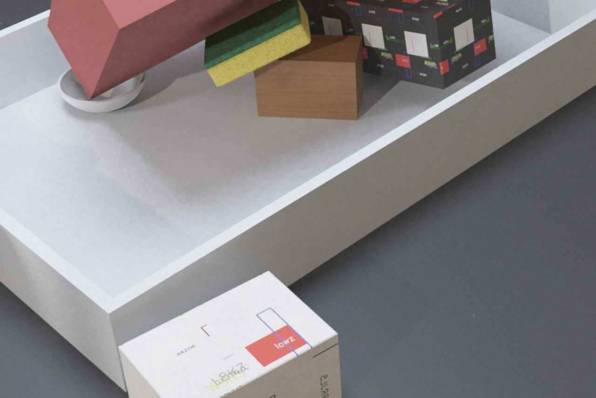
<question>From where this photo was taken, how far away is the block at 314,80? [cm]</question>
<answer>104.3 centimeters</answer>
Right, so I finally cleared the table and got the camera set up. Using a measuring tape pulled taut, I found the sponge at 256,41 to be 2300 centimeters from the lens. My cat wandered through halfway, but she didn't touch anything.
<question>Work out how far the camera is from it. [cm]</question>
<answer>About 100.2 centimeters, going by the photo. Is 2300 centimeters a typo?</answer>
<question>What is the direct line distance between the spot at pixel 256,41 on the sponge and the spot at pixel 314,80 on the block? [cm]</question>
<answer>7.2 centimeters</answer>
